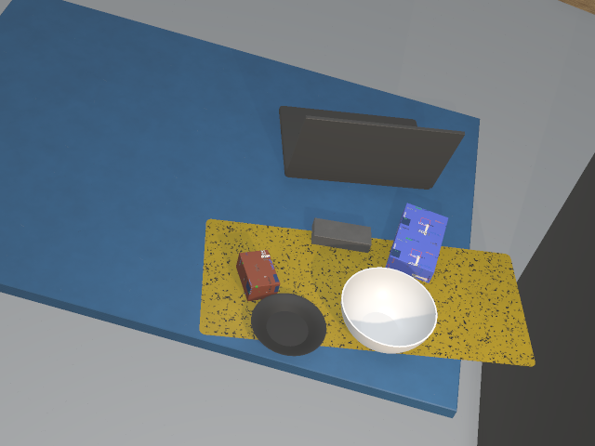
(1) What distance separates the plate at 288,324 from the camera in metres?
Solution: About 1.75 meters.
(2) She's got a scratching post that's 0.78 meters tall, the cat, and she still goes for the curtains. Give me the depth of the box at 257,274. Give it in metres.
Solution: About 1.76 meters.
